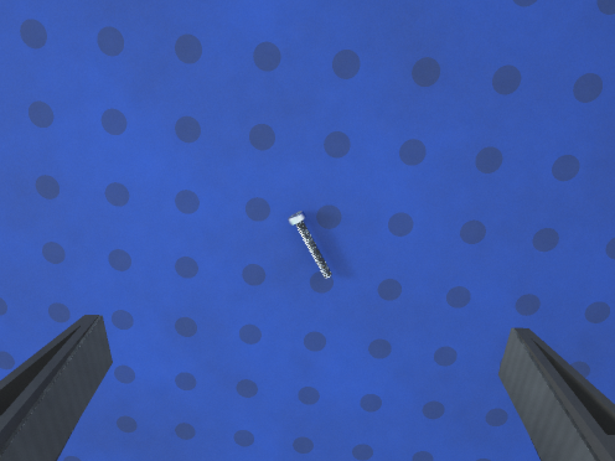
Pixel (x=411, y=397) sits 8.3 in from the camera.
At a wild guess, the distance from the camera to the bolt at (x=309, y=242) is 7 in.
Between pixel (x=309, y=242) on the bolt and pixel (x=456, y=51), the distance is 3.7 in.
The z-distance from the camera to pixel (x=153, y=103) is 6.9 in.
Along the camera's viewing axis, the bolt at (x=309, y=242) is 7.2 in out.
